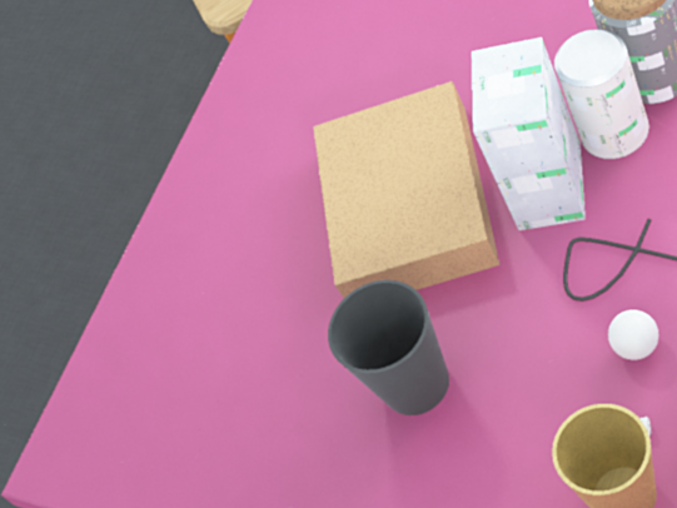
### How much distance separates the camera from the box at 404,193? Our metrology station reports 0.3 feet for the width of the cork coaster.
Roughly 4.6 feet.

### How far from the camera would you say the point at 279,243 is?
Roughly 4.9 feet.

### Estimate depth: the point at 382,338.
Roughly 4.4 feet.

